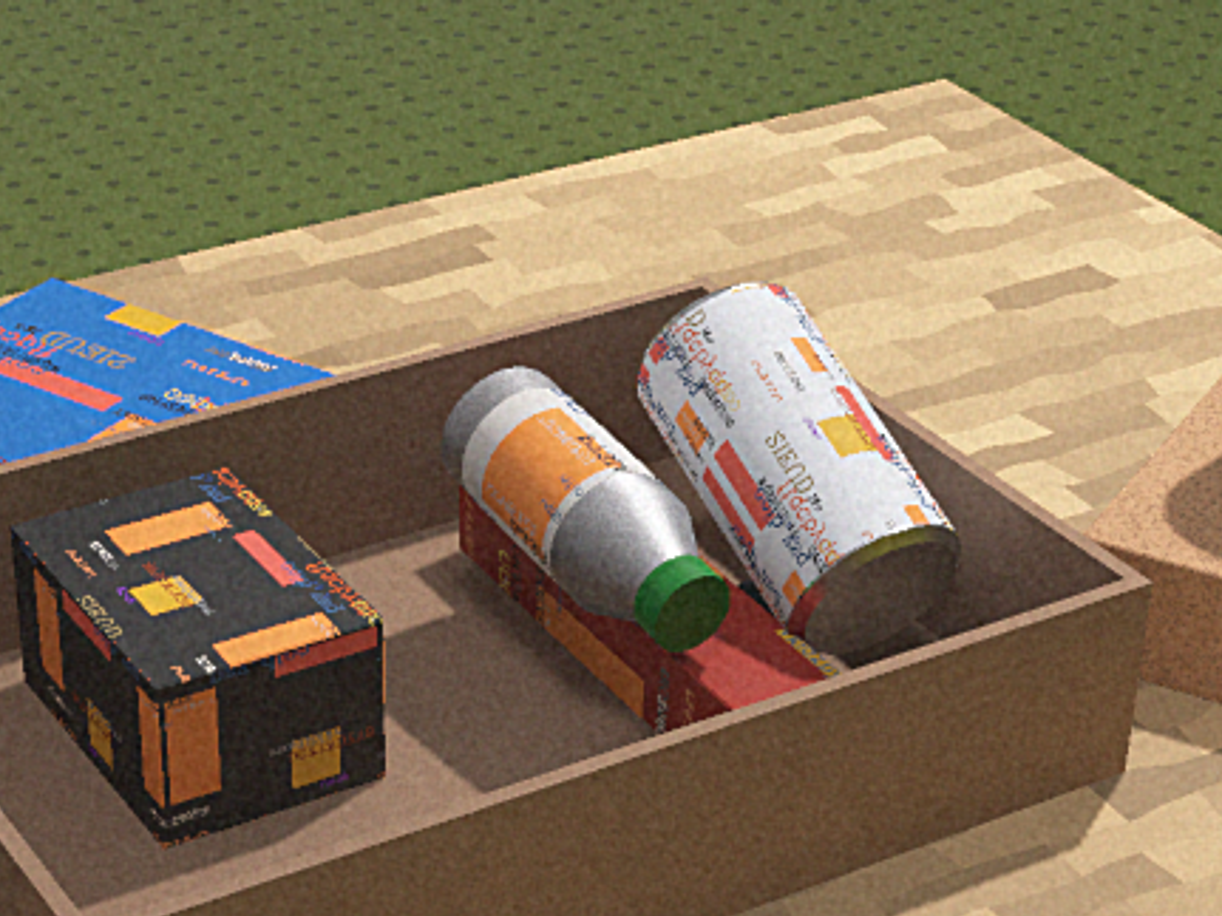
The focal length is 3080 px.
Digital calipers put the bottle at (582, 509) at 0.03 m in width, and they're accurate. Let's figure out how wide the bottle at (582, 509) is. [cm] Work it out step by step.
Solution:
Real size ~ 3.0 cm (from the question)
So the width is 3.0 cm.
